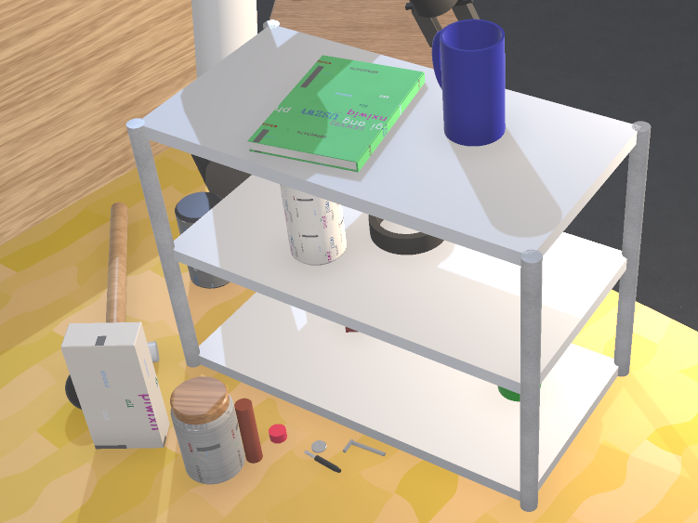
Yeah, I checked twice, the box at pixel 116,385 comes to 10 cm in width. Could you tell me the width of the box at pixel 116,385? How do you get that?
Actual size = 10.0 cm (as stated)
Answer: 10.0 cm
